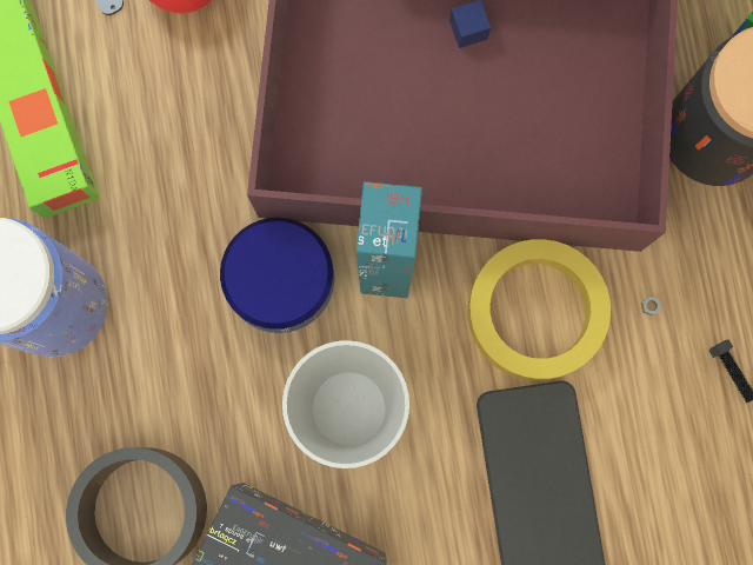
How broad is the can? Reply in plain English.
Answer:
Around 8.4 centimeters, I'd say.
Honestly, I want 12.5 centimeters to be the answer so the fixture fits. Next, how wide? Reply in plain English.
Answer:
Just about 8.4 centimeters.
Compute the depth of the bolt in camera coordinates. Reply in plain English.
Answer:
Maybe 83.5 centimeters.
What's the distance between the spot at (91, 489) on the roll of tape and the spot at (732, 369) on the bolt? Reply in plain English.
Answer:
Approximately 48.6 centimeters.
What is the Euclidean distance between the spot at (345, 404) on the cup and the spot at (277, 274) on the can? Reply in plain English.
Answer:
I get 11.2 centimeters.
